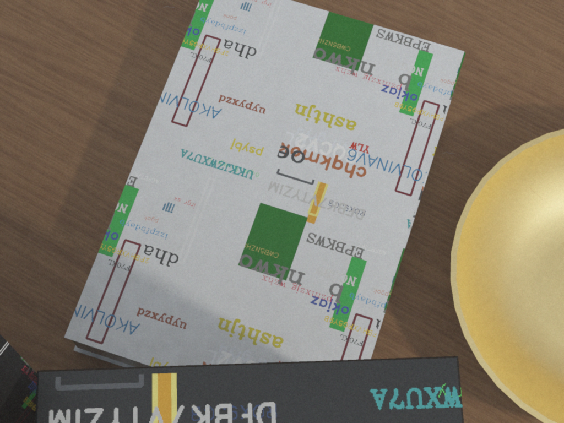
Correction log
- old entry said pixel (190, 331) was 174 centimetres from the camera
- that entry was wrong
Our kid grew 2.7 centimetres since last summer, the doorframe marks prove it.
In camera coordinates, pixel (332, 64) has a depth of 65 centimetres.
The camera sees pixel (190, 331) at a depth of 60 centimetres.
